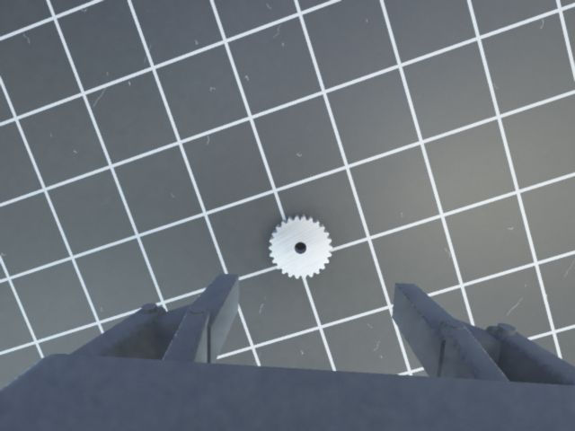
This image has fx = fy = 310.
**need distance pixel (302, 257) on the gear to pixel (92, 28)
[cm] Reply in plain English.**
In the real scene, pixel (302, 257) on the gear and pixel (92, 28) are separated by 21.1 centimeters, point to point.

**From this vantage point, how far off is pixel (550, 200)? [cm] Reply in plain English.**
The distance from the camera to pixel (550, 200) is 21.2 centimeters.

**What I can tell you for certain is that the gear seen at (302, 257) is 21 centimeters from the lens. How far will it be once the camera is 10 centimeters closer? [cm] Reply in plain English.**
That comes to 11 centimeters.

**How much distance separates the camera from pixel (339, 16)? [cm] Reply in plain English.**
The distance between the lens and pixel (339, 16) is 20.4 centimeters.

